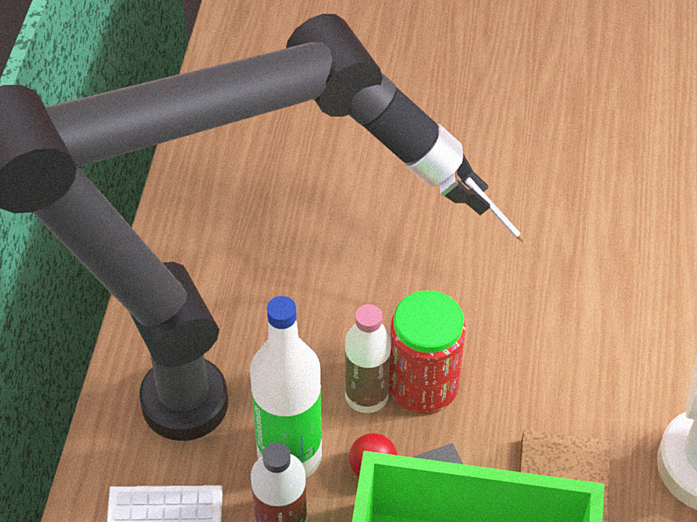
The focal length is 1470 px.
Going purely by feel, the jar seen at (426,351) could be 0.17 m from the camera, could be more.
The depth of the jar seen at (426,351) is 1.67 m.
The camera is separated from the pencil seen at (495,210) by 1.76 m.
